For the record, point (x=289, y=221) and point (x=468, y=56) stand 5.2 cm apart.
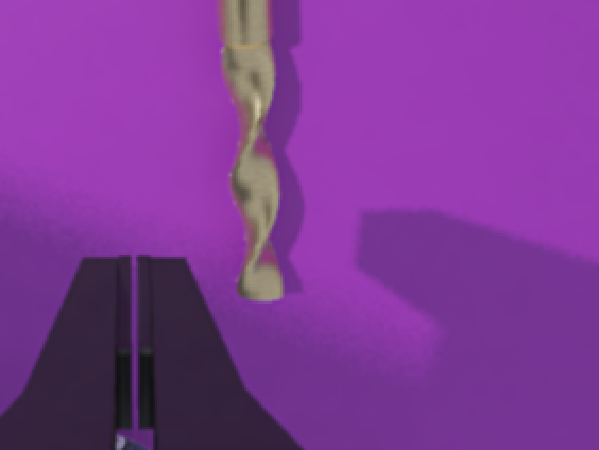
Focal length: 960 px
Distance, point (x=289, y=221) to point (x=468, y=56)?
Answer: 5.2 cm
